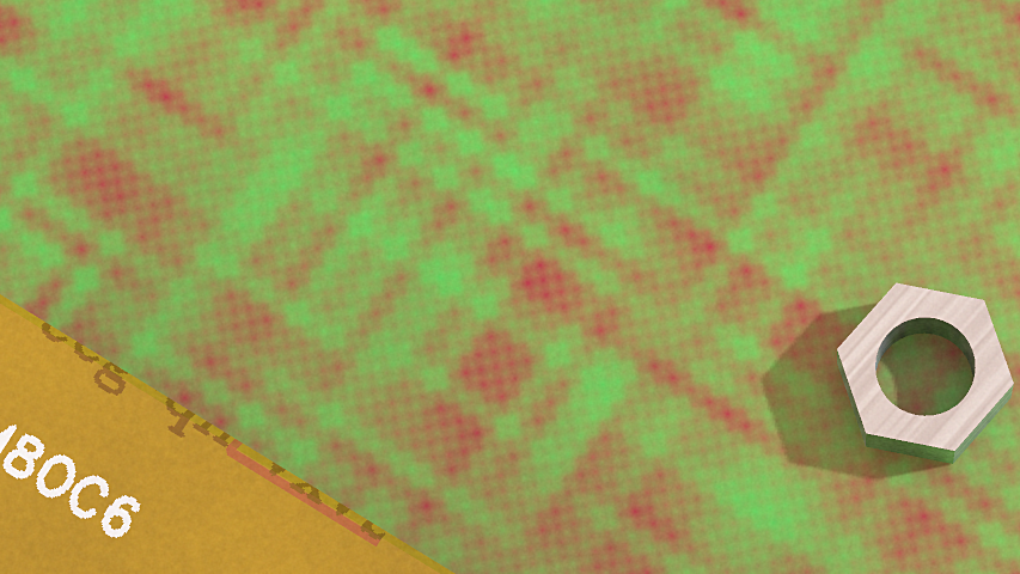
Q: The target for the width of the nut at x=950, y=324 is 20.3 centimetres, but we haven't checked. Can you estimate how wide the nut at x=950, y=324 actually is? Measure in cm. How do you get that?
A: Distance ≈ 42.1 cm
Edge pixels: (837, 356), (1012, 390)
Size in the image = √((1012 − 837)² + (390 − 356)²) = 178 px
Focal length ≈ 4100 px
Physical size = distance × size in the image ÷ focal length = 42.1 × 178 ÷ 4100 = 1.8 cm
